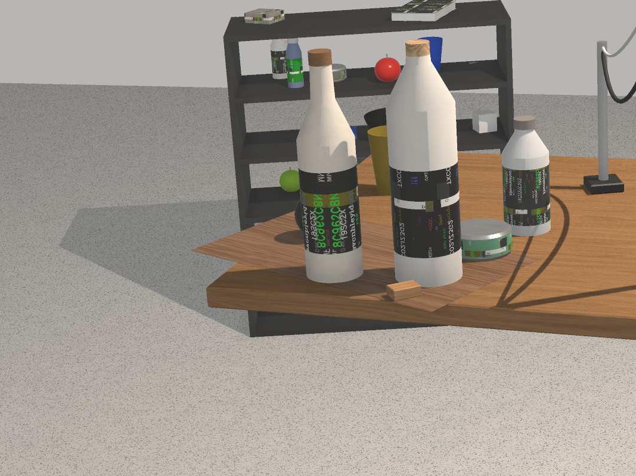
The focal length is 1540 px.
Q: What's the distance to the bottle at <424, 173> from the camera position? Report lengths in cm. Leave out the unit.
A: 193
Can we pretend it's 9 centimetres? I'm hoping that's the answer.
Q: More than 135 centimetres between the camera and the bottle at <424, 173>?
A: Yep.
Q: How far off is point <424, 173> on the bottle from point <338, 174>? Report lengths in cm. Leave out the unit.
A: 12
